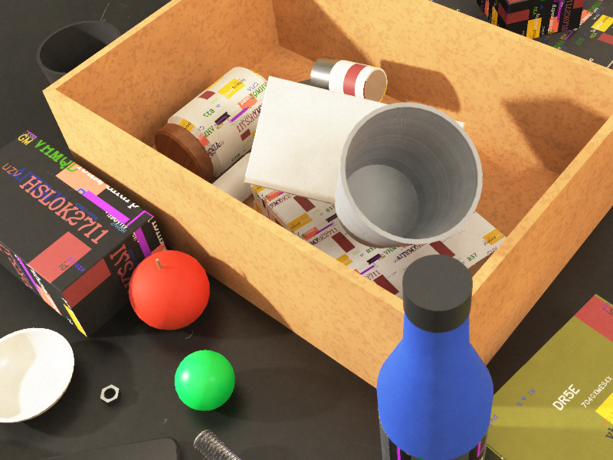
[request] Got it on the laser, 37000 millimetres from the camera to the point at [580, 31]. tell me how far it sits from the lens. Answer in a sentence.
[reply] It looks closer to 759 millimetres, so I'd double-check that 37000 millimetres.
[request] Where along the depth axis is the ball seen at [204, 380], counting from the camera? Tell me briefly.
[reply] 548 millimetres.
